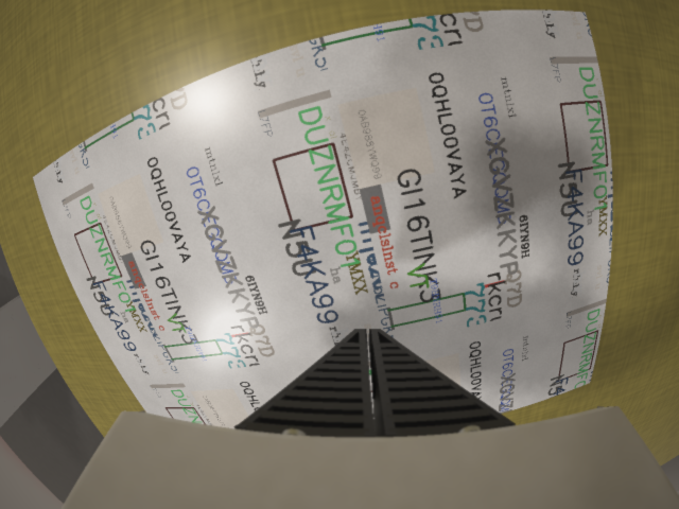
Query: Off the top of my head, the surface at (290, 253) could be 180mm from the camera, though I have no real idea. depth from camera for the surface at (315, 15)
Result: 105mm.
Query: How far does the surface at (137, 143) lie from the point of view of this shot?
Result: 125mm or so.
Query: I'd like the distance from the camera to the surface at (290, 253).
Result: Maybe 140mm.
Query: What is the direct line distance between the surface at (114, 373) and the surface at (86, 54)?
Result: Looks like 193mm.
